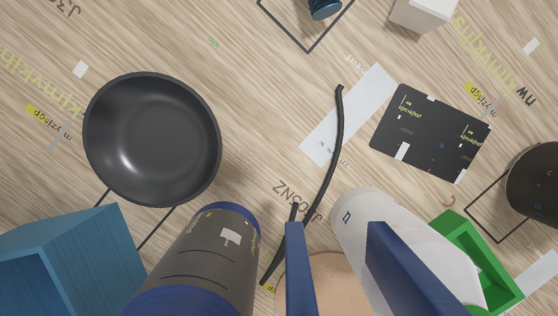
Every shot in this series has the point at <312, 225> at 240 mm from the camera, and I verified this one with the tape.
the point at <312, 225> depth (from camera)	240 mm
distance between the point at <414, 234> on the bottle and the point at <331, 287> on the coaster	147 mm
